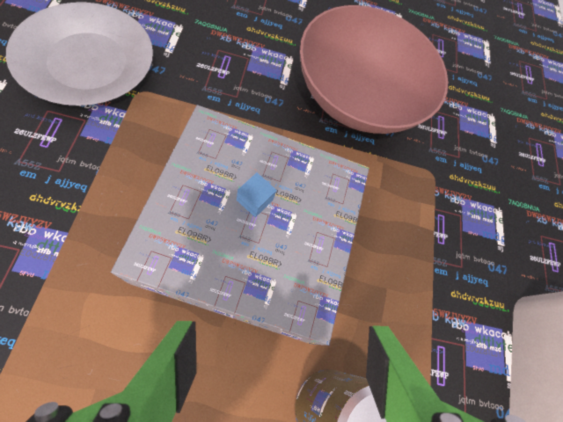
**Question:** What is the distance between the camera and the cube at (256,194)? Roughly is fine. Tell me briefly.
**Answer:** It's about 0.29 m away.

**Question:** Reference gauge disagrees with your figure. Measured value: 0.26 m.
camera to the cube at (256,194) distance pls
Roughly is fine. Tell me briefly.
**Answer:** 0.26 m, going by the figure you gave.

